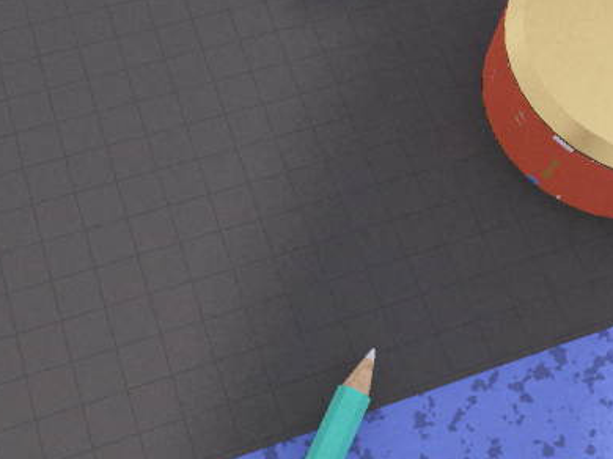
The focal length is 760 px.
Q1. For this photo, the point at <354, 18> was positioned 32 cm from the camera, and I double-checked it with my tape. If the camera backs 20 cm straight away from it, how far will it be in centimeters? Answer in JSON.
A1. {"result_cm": 52}

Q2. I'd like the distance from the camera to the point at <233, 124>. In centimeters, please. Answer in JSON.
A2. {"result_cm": 29.9}

